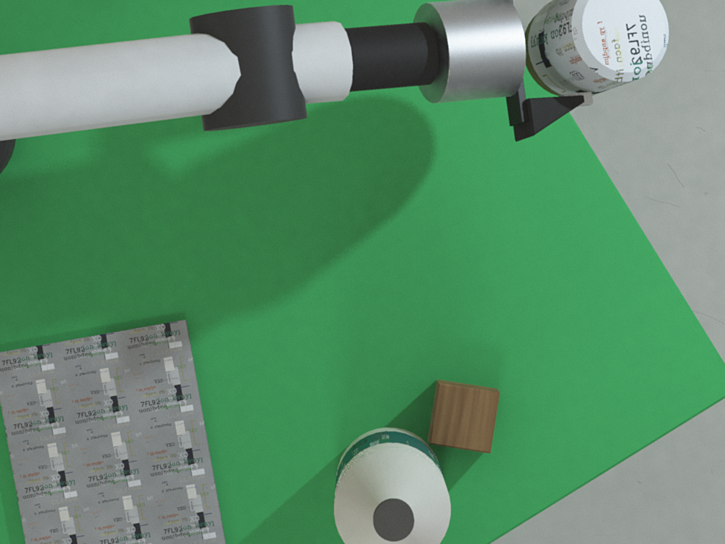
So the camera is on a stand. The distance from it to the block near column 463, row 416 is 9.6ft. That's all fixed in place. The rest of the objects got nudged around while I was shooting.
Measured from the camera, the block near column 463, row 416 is 9.6ft away.
